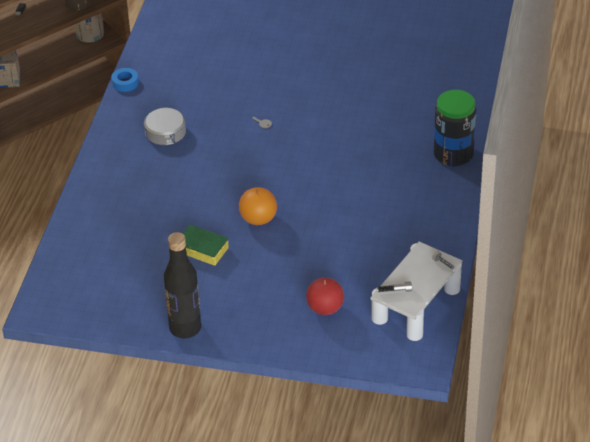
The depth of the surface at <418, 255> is 3.37 meters.
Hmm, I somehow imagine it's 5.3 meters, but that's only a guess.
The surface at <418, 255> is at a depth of 3.37 meters.
